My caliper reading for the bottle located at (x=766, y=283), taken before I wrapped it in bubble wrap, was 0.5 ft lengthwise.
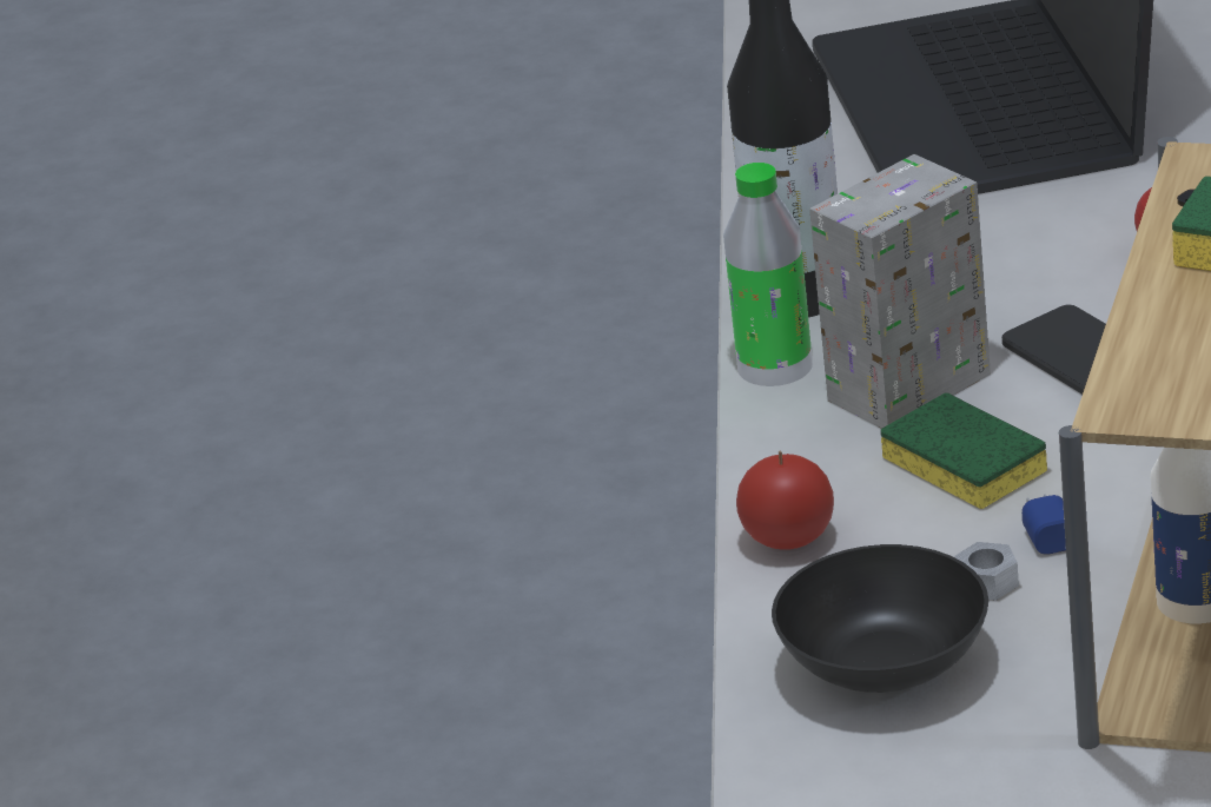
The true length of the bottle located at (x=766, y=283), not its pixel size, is 0.5 ft.
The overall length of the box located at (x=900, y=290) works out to 0.5 ft.
